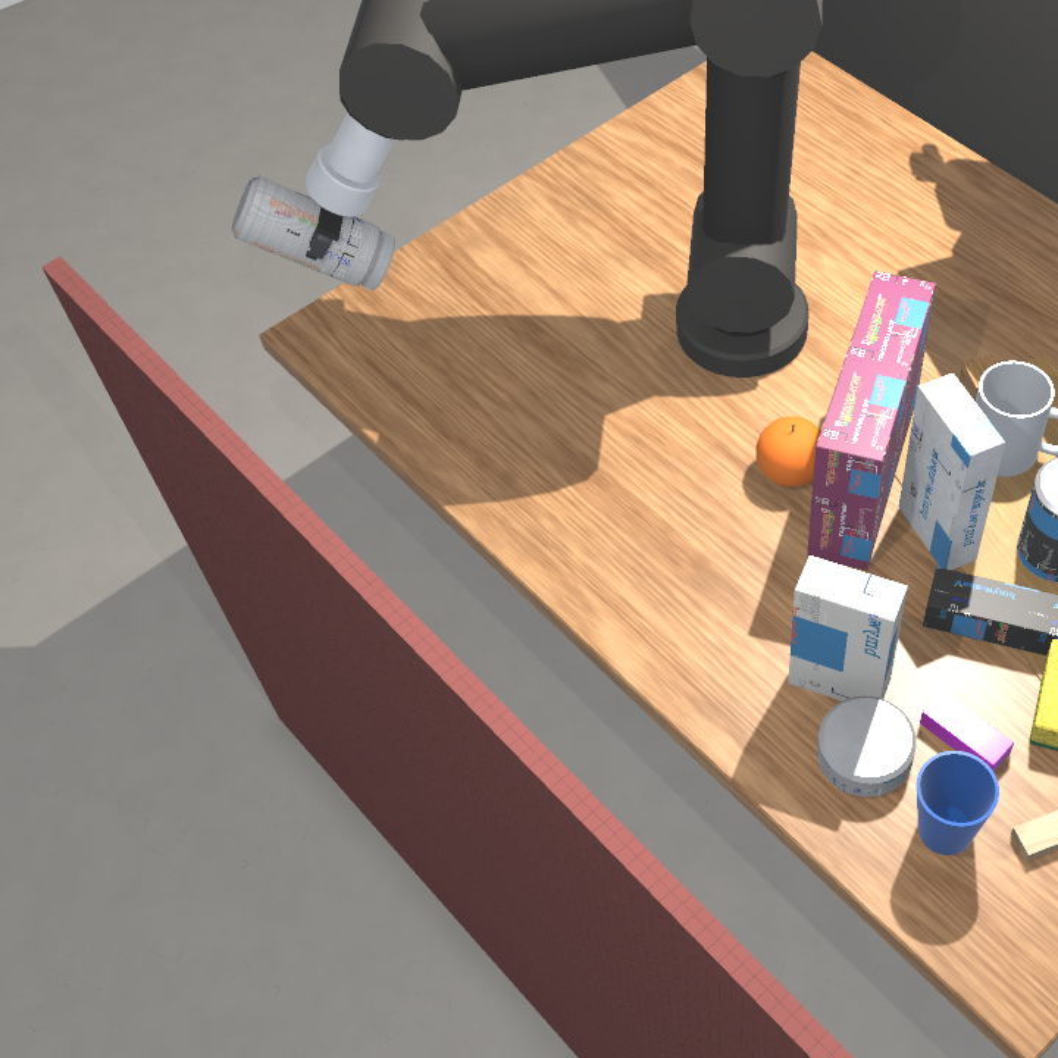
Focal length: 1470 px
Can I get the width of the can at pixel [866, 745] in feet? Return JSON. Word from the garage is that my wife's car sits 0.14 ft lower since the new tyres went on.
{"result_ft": 0.3}

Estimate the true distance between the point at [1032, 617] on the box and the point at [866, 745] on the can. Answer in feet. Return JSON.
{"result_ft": 0.7}

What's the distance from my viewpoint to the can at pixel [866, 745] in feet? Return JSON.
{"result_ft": 4.2}

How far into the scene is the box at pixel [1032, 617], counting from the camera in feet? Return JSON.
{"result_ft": 4.4}

